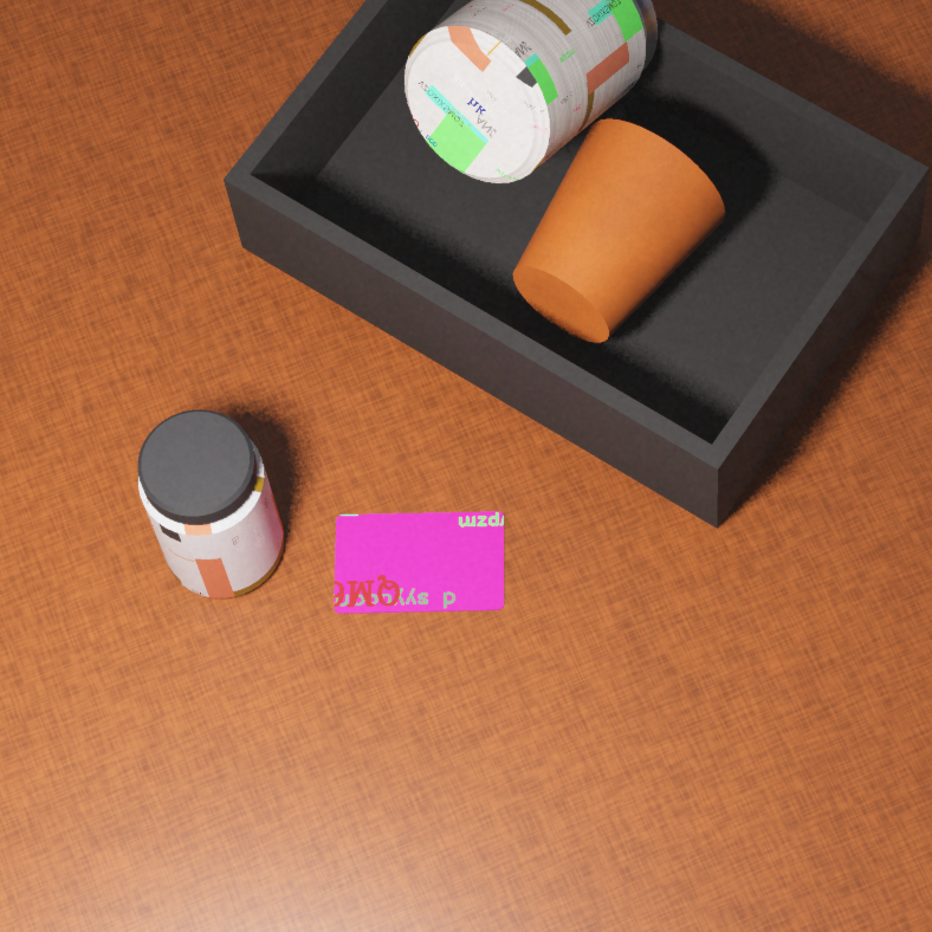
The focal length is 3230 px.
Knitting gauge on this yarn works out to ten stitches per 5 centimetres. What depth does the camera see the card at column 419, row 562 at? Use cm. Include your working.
Real size ≈ 8.6 cm
Edges: (335, 564), (503, 560)
Apparent size = sqrt((503 - 335)^2 + (564 - 560)^2) = 168 px
Depth = focal length * real size / apparent size = 3230 * 8.6 / 168 = 165.3 cm
